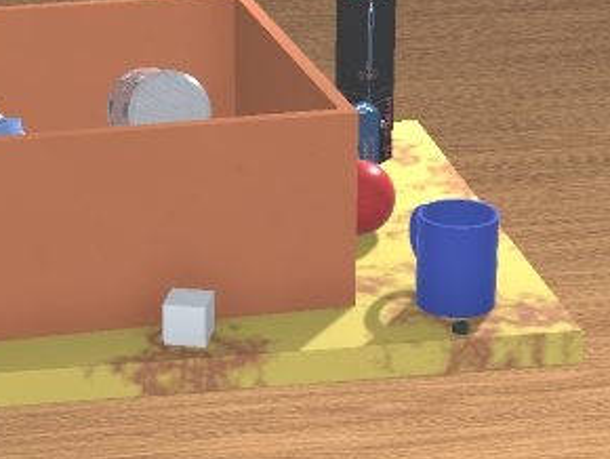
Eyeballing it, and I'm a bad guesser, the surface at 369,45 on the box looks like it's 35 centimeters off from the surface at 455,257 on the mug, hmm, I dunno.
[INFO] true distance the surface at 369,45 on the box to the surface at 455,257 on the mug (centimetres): 37
